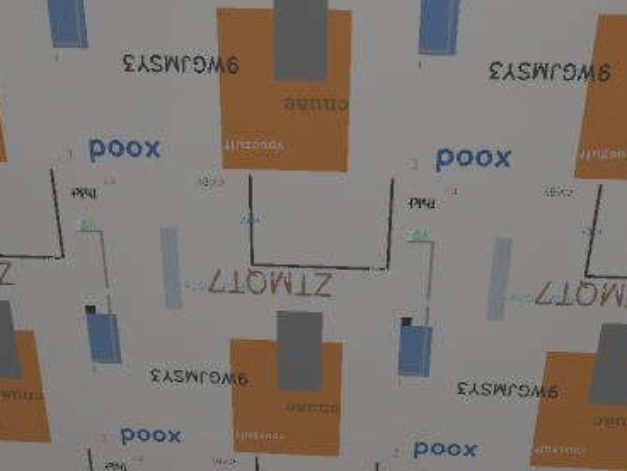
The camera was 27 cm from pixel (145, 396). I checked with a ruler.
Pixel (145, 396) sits 27 cm from the camera.
